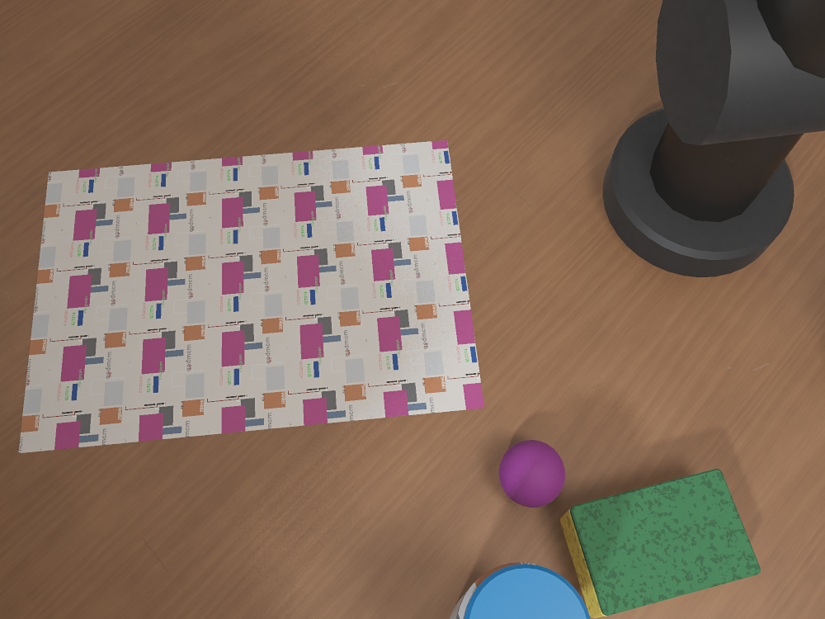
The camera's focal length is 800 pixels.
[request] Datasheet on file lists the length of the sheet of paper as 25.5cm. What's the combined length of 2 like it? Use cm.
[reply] 51cm.
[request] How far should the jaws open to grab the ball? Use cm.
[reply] 3.3cm.
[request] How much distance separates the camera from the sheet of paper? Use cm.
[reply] 47.4cm.
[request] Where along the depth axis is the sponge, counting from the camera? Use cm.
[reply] 38.4cm.
